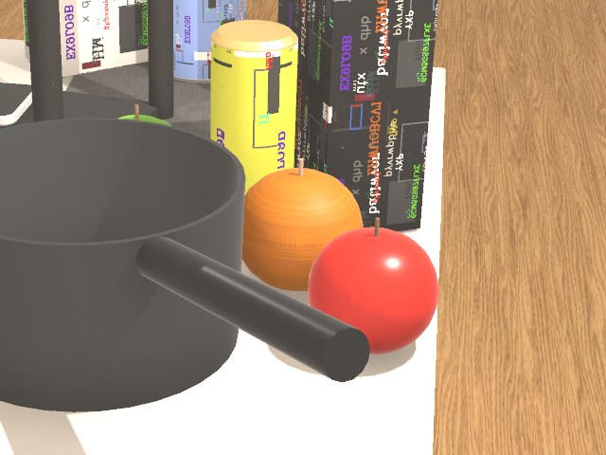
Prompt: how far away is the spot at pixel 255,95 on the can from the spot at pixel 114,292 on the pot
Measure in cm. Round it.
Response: 20 centimetres.

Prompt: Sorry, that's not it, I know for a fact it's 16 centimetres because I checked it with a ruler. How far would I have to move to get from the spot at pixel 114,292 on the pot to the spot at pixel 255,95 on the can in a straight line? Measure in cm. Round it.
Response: 16 centimetres.

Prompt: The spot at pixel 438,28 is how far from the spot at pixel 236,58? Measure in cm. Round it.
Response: 288 centimetres.

